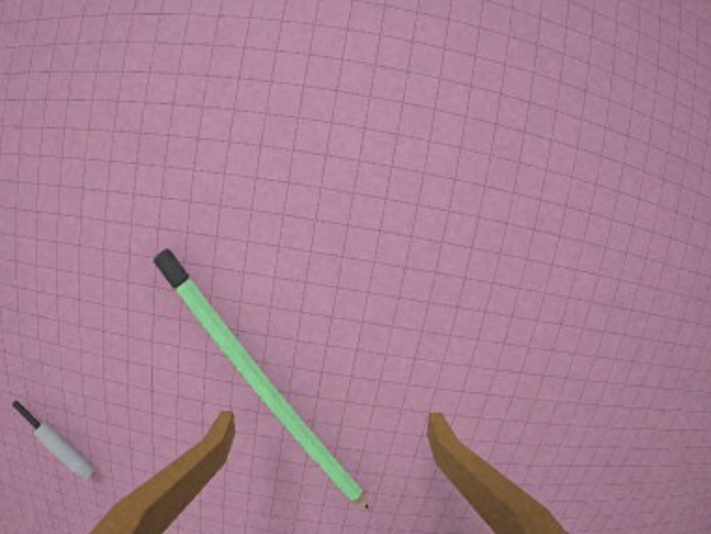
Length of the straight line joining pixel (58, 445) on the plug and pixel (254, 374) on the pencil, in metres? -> 0.112
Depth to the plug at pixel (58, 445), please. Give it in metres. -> 0.173
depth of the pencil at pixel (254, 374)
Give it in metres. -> 0.168
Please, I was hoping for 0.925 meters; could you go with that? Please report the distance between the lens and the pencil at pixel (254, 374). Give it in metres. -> 0.168
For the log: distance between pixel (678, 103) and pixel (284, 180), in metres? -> 0.172
